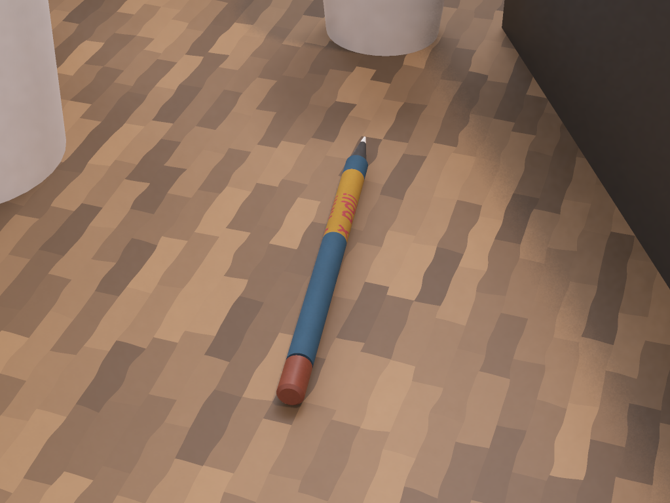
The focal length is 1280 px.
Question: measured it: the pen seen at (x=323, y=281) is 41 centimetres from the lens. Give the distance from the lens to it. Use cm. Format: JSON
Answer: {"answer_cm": 41}

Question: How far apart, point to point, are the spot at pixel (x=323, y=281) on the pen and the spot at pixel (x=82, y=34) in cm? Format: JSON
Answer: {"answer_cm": 21.5}

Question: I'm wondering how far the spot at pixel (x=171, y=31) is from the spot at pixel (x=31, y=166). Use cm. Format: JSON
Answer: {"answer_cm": 13.1}

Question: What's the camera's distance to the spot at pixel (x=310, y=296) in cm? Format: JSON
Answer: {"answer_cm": 40.5}

